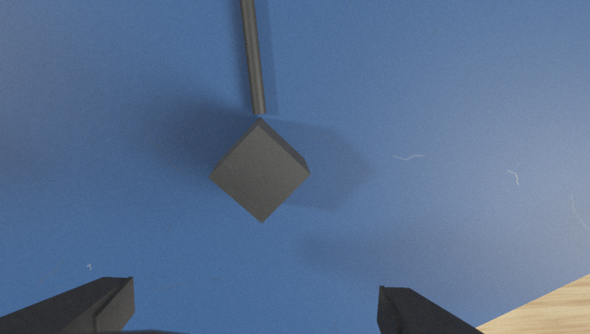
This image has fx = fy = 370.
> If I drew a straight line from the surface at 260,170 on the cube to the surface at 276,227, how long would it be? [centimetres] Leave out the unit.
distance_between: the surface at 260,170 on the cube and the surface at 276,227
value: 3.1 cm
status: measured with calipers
3.1
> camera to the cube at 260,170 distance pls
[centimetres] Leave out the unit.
9.8
